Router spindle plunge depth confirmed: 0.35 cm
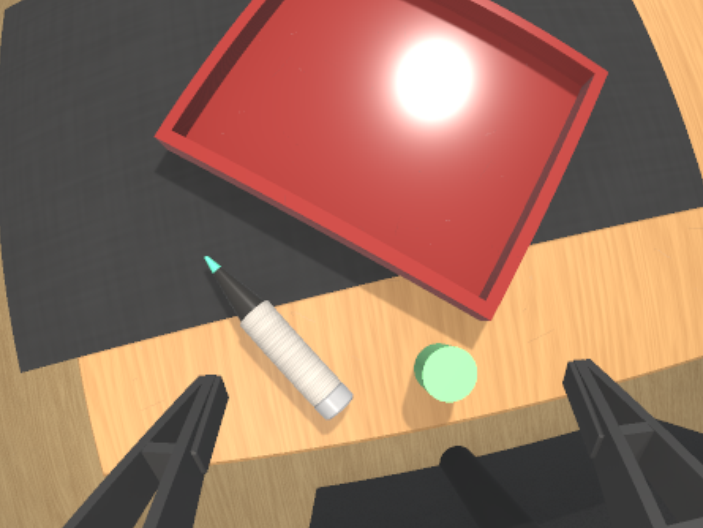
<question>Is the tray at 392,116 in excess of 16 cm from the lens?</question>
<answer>Yes</answer>
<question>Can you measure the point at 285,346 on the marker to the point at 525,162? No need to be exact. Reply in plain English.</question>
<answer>Approximately 15 cm.</answer>
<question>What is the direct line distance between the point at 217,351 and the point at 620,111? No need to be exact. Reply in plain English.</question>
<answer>26 cm</answer>
